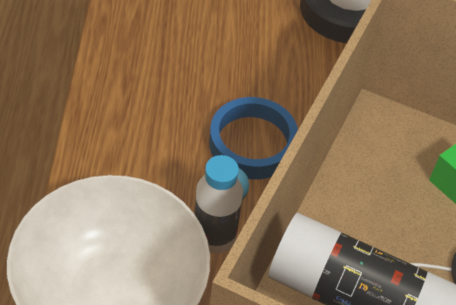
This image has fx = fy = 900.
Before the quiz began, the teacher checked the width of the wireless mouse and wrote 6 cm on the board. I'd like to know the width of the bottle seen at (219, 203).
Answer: about 4 cm
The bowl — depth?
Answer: about 88 cm
